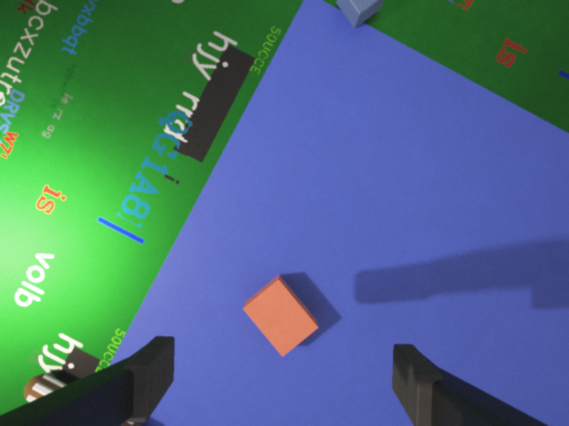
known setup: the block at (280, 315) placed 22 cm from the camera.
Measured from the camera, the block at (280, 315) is 22 cm away.
